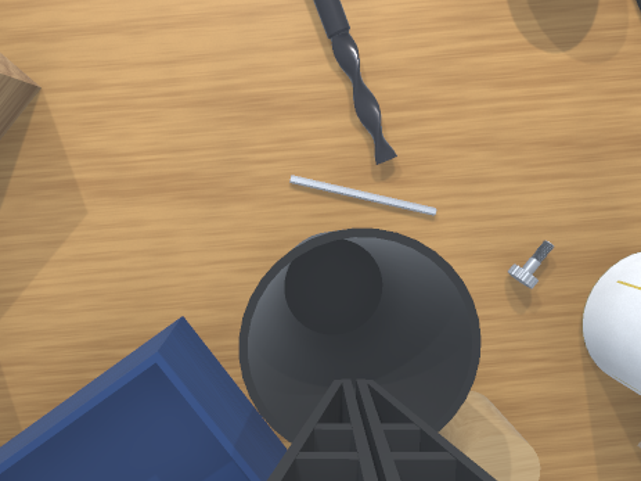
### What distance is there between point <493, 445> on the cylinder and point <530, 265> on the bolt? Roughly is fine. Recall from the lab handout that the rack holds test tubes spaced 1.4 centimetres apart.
Just about 9 centimetres.

